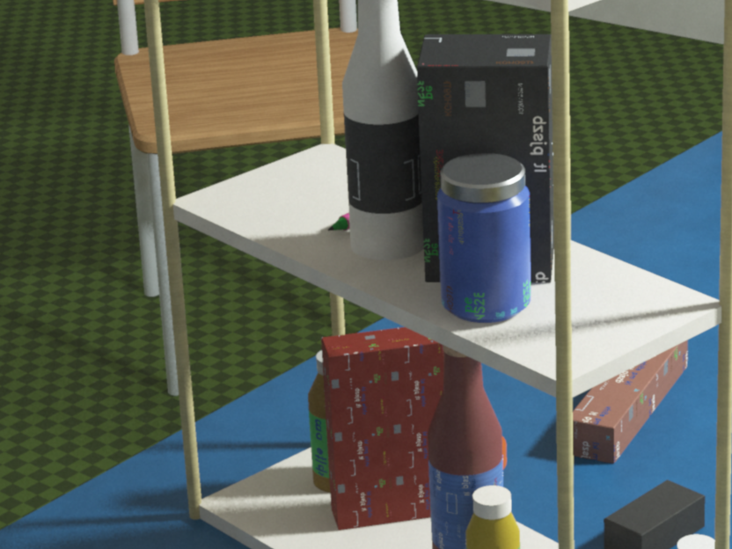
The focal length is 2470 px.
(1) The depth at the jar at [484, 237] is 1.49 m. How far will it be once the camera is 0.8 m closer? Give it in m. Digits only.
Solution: 0.69
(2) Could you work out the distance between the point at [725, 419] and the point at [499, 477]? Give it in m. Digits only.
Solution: 0.17
